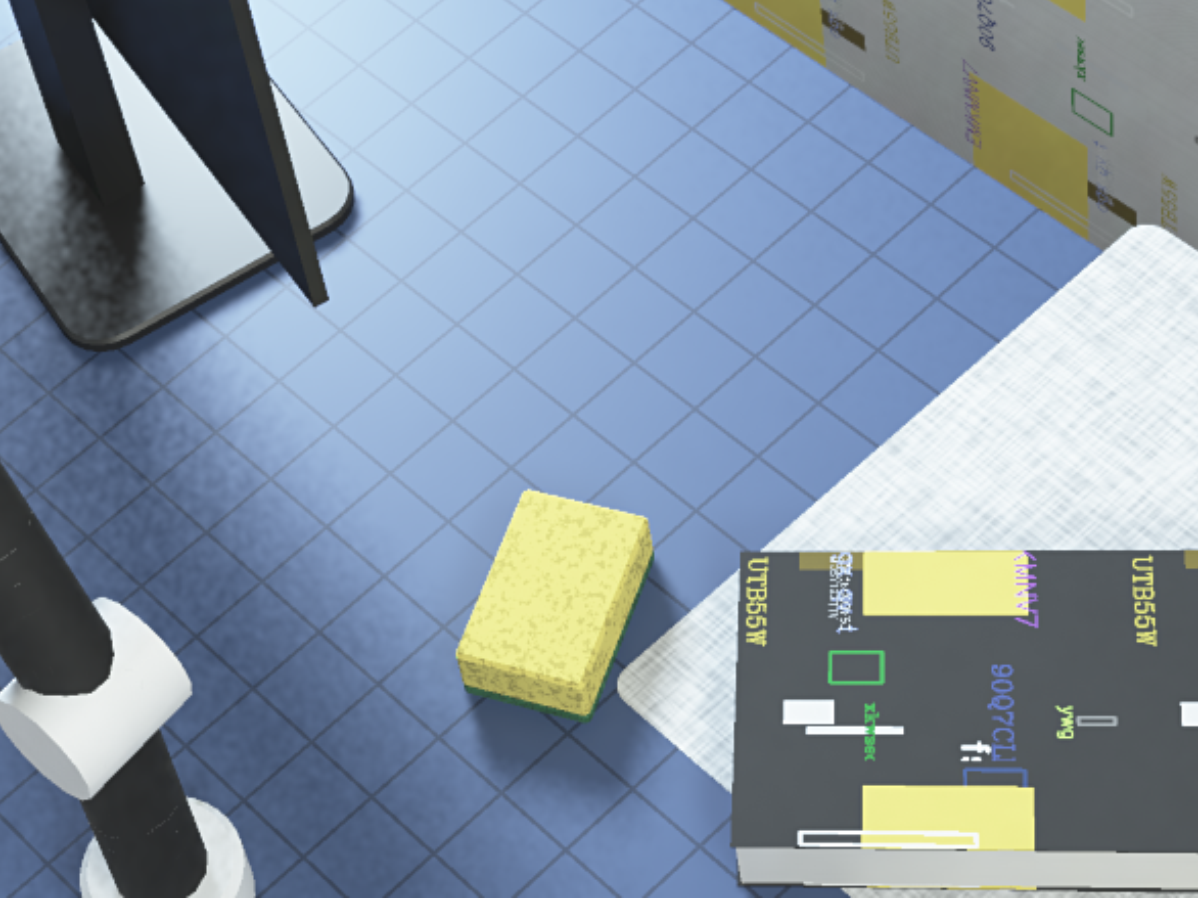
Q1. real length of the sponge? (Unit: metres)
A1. 0.1 m

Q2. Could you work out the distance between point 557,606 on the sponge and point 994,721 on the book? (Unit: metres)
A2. 0.2 m

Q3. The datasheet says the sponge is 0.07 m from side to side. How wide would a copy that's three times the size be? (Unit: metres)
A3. 0.21 m

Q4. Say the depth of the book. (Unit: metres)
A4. 1.59 m

